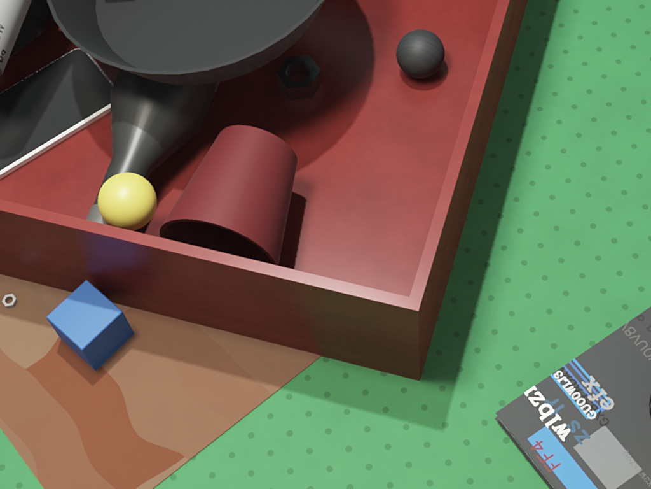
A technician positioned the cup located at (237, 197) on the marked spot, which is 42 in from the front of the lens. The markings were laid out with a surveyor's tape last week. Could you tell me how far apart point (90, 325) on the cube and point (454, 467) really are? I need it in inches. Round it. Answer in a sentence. I get 14 in.
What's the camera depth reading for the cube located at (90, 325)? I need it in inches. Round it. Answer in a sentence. The camera is 43 in from the cube located at (90, 325).
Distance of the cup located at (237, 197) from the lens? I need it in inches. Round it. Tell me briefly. According to the information above, 42 in.
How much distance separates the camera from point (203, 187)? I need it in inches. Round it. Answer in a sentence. It's 42 in away.
